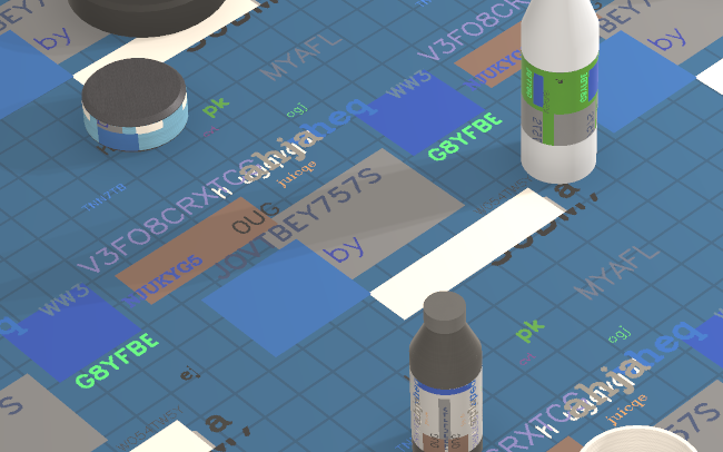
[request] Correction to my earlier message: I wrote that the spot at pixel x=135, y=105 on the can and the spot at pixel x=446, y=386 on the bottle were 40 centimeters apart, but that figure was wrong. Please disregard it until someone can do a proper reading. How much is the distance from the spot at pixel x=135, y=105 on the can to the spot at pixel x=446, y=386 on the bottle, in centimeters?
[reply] 45 centimeters
